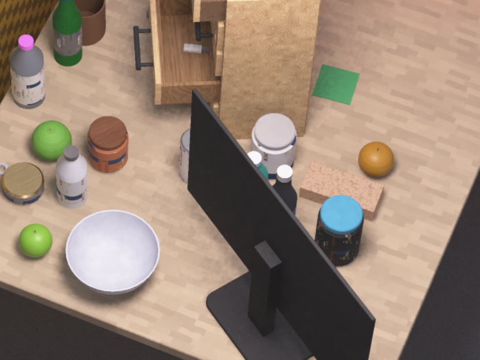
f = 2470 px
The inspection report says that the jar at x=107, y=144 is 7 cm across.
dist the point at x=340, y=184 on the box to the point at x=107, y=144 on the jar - 41 cm
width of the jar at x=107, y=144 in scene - 7 cm
